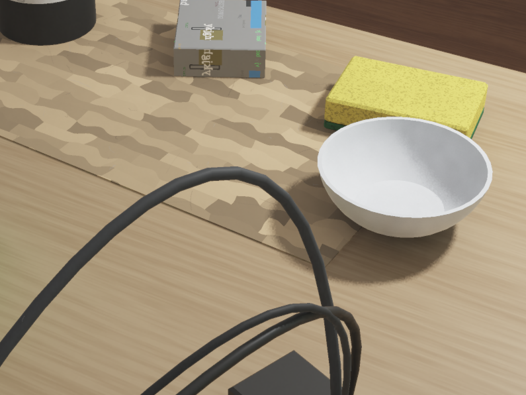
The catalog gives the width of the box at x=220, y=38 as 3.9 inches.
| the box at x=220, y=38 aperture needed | 3.9 inches |
